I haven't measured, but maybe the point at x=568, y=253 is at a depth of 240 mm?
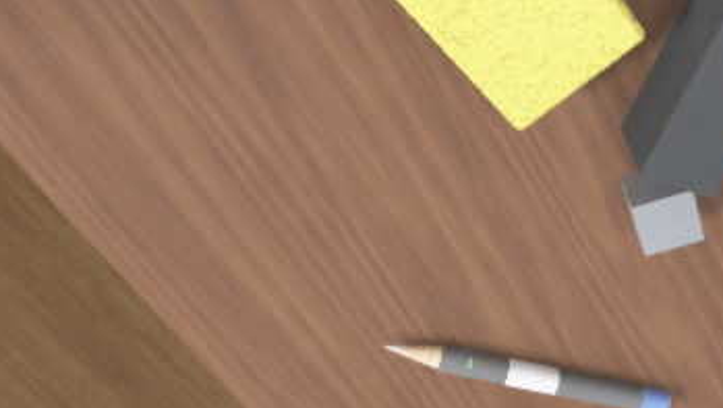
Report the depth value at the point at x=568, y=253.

I'd say 355 mm.

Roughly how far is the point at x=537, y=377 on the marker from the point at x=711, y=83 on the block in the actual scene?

I get 175 mm.

